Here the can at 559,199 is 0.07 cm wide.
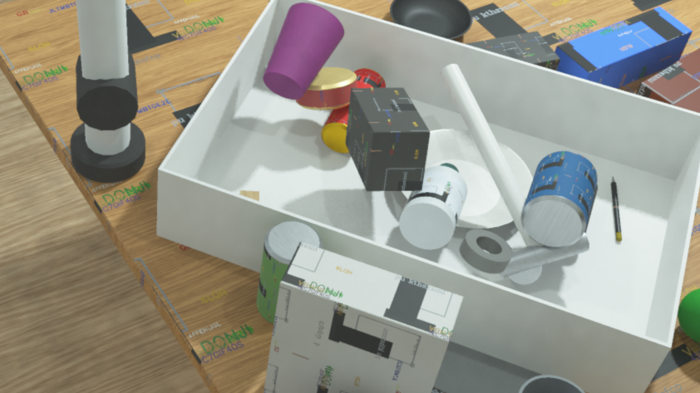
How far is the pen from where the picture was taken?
Roughly 1.46 metres.
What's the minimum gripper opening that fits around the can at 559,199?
It looks closer to 0.07 metres, so I'd double-check that 0.07 cm.
